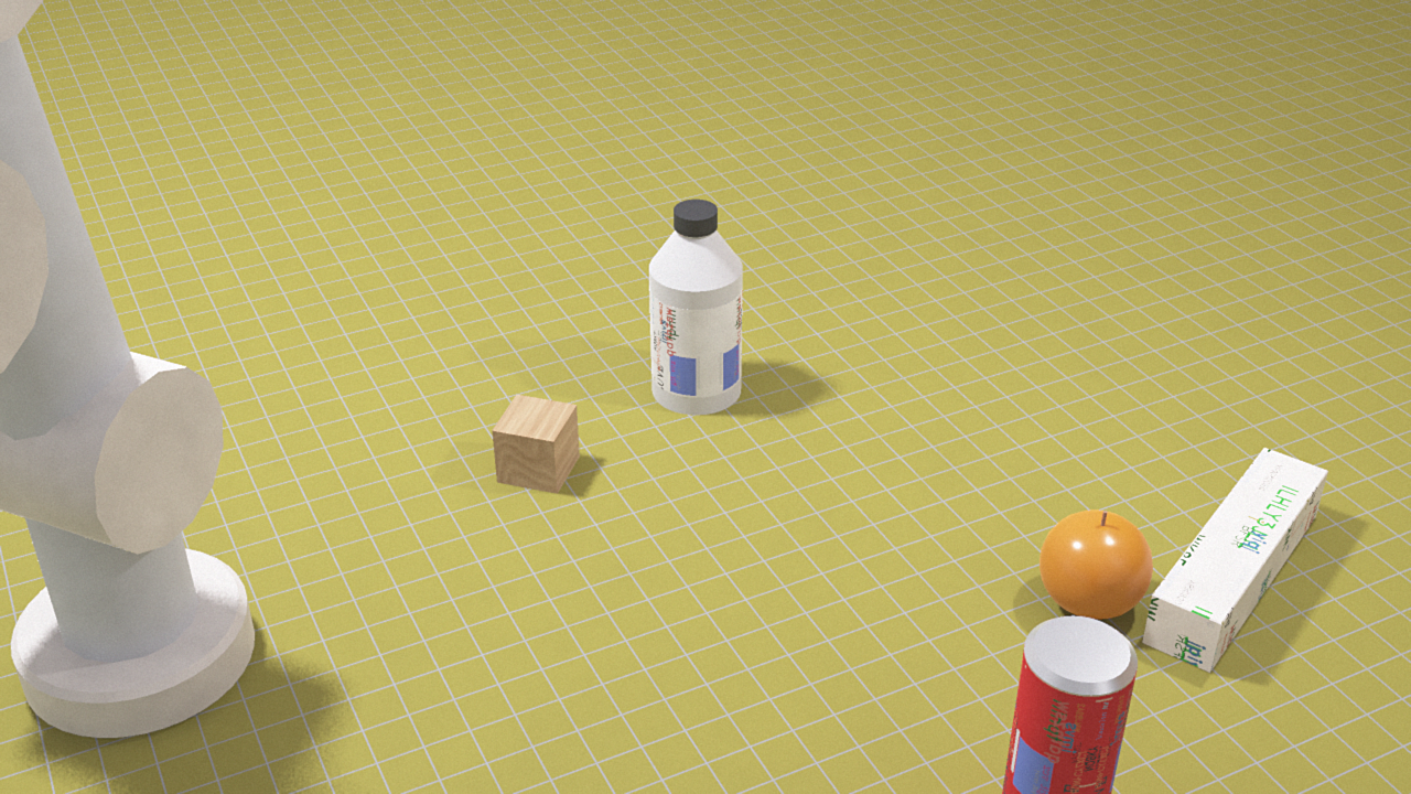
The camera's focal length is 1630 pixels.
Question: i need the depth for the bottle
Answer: 1108 mm

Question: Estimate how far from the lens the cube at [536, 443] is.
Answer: 1064 mm

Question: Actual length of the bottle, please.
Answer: 154 mm

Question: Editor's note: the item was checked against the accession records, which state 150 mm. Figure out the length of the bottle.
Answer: 150 mm

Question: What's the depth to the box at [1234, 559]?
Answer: 941 mm

